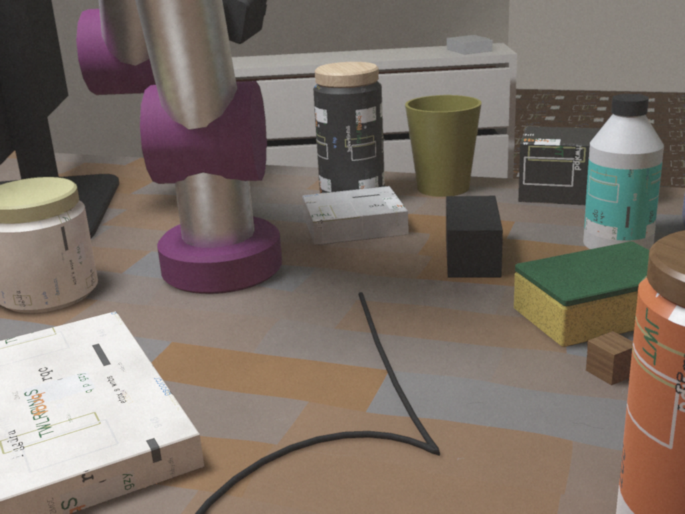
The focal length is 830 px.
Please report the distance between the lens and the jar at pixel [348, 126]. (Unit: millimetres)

847 mm

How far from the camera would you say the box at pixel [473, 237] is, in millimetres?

704 mm

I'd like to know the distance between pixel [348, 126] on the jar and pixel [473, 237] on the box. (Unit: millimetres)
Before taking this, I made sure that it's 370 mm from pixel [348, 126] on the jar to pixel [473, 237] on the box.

370 mm

